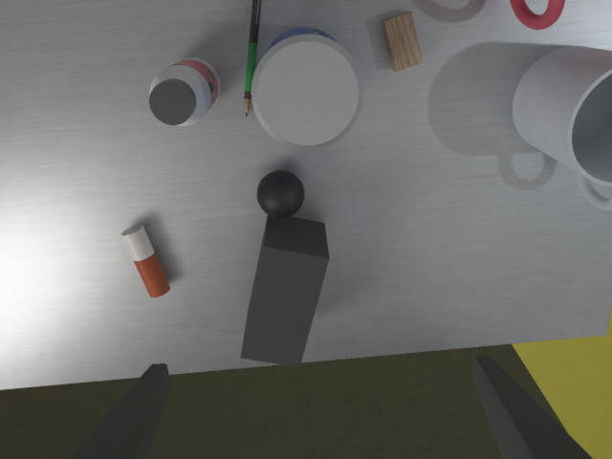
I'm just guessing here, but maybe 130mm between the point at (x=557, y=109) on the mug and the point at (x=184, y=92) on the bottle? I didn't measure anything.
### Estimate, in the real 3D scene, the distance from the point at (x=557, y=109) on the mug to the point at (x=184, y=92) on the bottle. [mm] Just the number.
267

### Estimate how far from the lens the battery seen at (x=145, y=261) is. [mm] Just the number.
471

